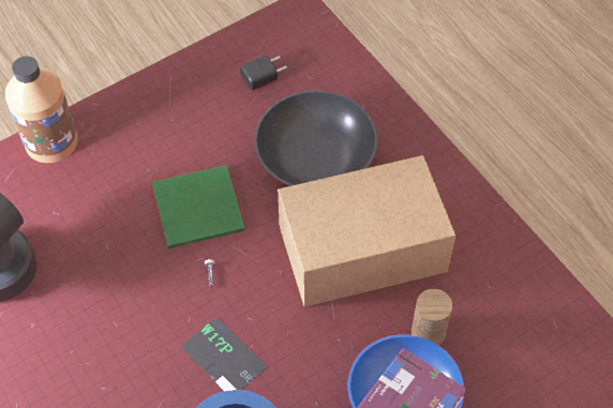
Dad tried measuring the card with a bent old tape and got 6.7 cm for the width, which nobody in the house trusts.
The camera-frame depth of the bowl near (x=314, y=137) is 134.6 cm.
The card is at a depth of 120.3 cm.
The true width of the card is 5.2 cm.
